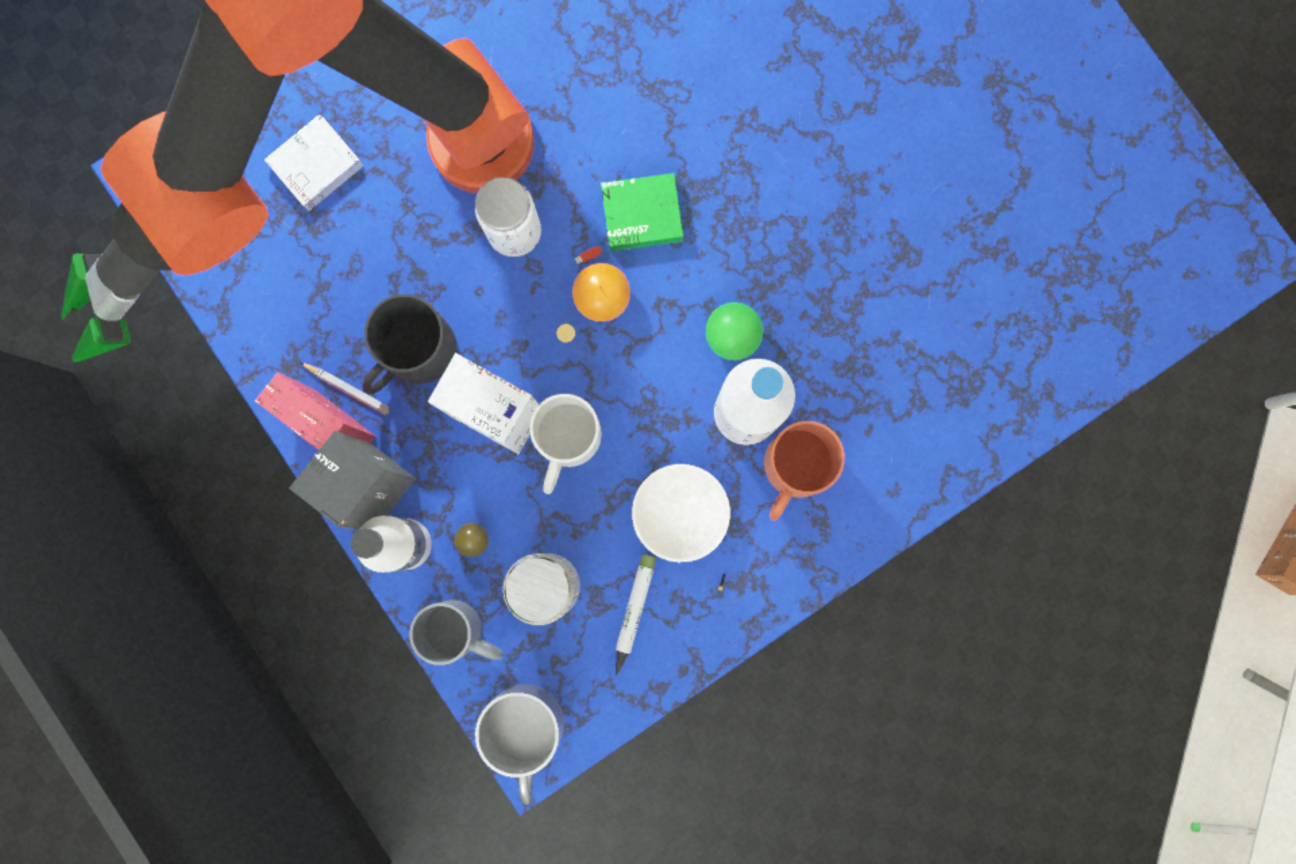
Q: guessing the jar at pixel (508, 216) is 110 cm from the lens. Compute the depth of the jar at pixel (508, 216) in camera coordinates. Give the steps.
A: Actual size ≈ 6.2 cm
Endpoints: (482, 229), (533, 204)
Apparent size = sqrt((533 - 482)^2 + (229 - 204)^2) = 57 px
Focal length ≈ 1390 px
Distance = focal length * actual size / apparent size = 1390 * 6.2 / 57 = 151.2 cm
